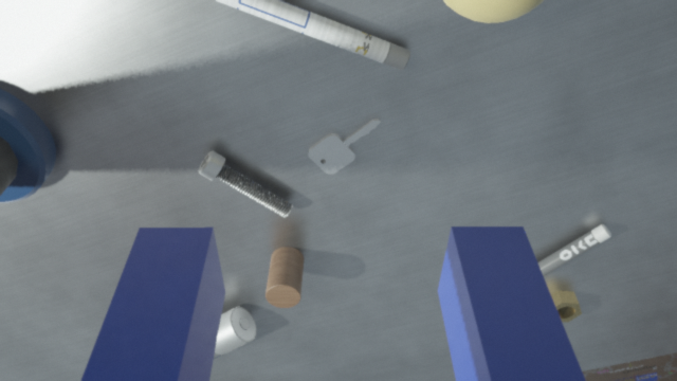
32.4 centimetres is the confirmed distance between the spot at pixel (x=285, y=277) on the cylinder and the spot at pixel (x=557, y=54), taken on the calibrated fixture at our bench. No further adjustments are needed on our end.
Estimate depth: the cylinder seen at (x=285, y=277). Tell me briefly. 54 centimetres.
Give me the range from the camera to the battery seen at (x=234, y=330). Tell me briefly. The camera is 60.5 centimetres from the battery seen at (x=234, y=330).
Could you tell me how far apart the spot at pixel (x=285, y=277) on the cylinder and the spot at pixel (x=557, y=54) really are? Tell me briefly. 32.4 centimetres
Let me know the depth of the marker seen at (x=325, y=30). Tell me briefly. The depth is 40.7 centimetres.
